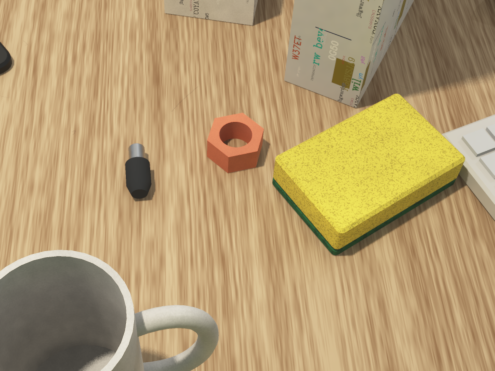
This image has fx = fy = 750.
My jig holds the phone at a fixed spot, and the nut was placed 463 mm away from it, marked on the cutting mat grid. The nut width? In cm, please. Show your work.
Depth ≈ 46.3 cm (from the question)
Endpoints: (209, 135), (260, 150)
Size in the image = √((260 − 209)² + (150 − 135)²) = 53 px
Physical size = depth × size in the image / focal length = 46.3 × 53 / 750 = 3.3 cm
